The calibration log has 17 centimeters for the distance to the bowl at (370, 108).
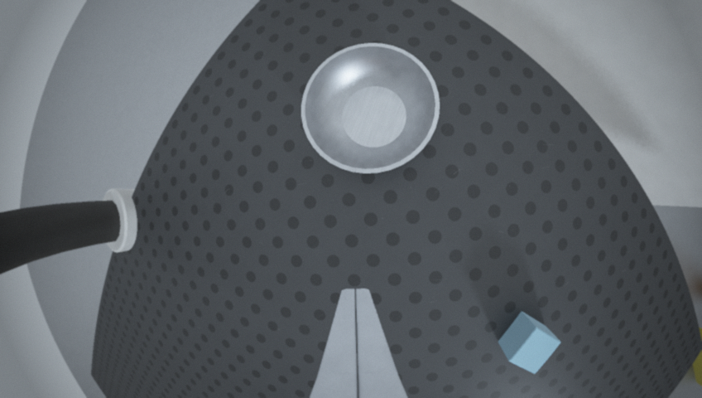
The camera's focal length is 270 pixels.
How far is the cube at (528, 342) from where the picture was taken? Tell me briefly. 12.6 centimeters.
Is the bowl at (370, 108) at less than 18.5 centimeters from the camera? yes
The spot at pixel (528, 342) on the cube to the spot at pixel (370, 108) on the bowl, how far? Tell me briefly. I get 18.3 centimeters.
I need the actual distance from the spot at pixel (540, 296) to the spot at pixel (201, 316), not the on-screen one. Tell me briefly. I get 27.9 centimeters.
